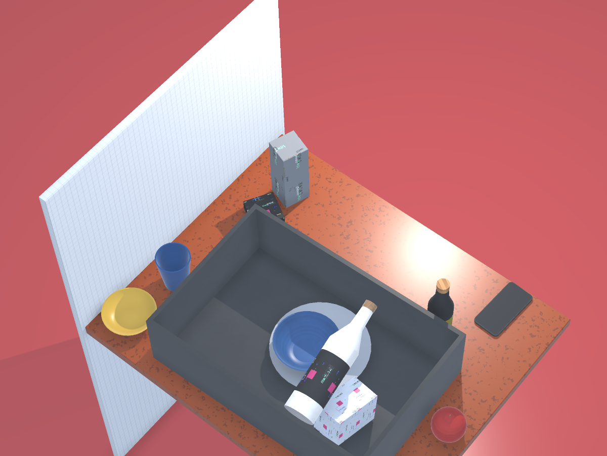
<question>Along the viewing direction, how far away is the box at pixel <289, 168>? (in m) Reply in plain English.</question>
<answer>Roughly 3.64 m from the viewpoint.</answer>
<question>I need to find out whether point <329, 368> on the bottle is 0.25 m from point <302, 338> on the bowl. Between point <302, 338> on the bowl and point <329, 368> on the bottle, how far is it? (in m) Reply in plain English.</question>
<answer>0.26 m or so.</answer>
